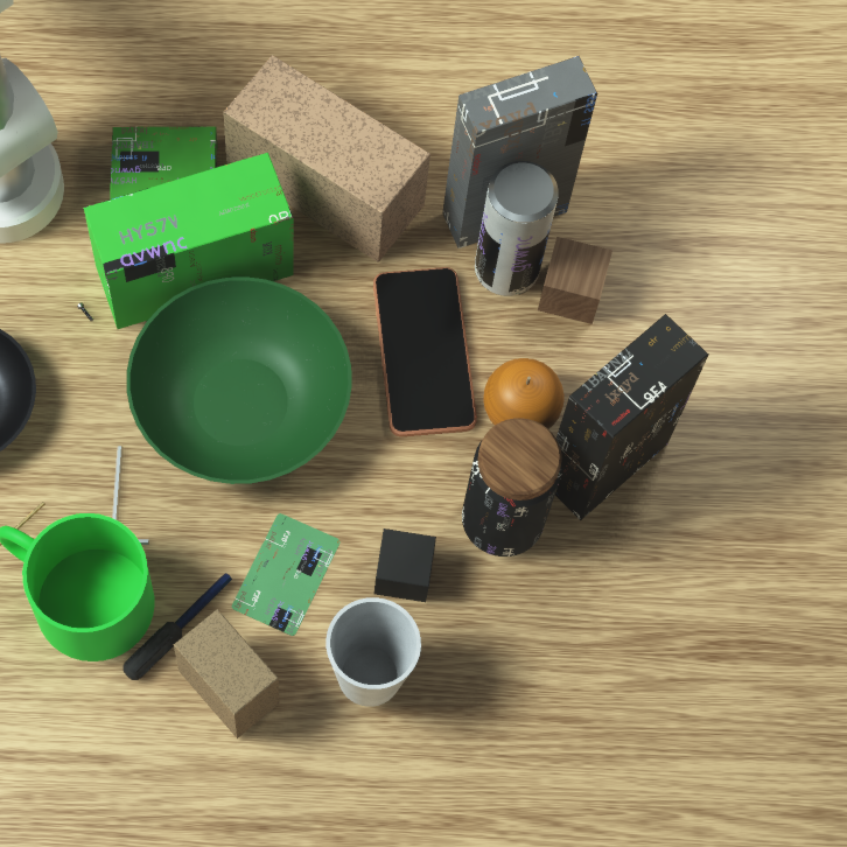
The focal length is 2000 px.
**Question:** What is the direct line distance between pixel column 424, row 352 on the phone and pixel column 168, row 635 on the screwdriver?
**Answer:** 0.31 m

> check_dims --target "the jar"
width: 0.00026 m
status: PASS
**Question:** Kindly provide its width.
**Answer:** It looks closer to 0.06 m, so I'd double-check that 0.00026 m.

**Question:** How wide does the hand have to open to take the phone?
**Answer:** 0.07 m

